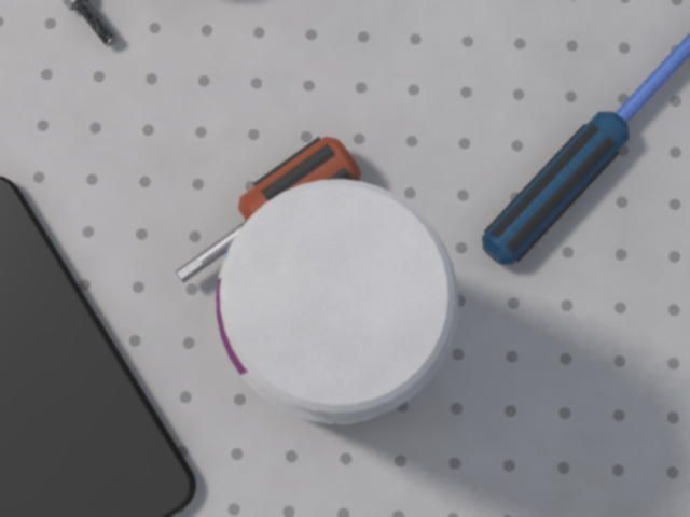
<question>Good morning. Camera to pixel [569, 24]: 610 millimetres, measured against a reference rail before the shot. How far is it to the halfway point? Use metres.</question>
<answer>0.305</answer>
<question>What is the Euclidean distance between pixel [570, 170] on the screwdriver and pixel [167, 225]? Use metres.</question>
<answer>0.185</answer>
